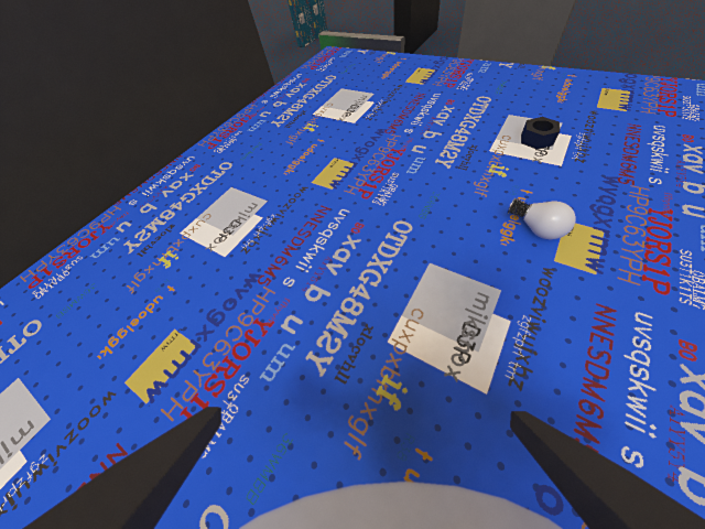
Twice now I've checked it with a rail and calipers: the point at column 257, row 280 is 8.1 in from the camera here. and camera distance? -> That's given as 8.1 in.
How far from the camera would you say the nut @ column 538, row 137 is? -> The depth is 9.5 in.
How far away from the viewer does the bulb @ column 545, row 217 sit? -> 7.1 in.
